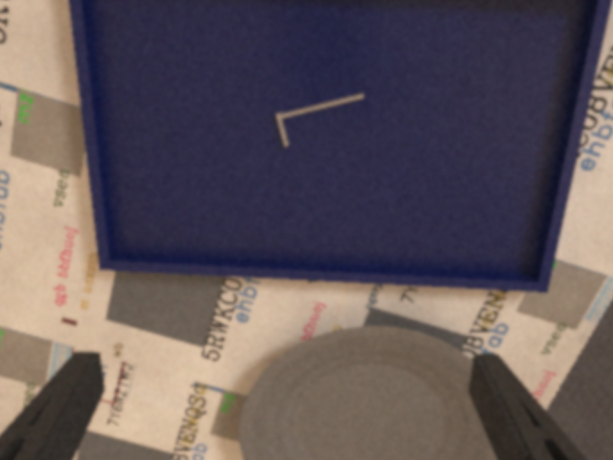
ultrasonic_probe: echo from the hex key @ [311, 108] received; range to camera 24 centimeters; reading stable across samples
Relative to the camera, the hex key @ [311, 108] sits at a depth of 24 centimeters.
